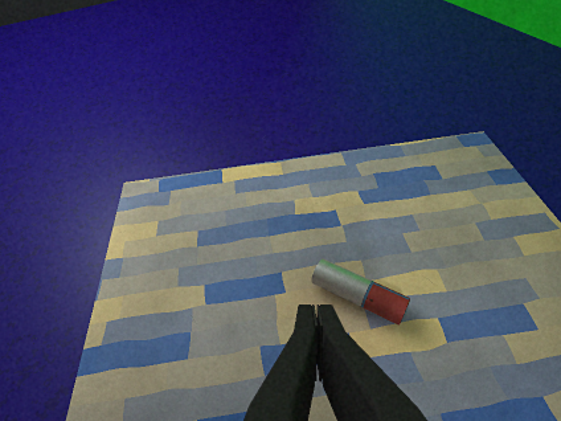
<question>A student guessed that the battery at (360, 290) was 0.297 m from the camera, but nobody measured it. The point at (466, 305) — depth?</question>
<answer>About 0.249 m</answer>
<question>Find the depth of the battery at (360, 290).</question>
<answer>About 0.242 m</answer>
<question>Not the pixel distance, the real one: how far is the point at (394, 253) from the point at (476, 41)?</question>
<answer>About 0.427 m</answer>
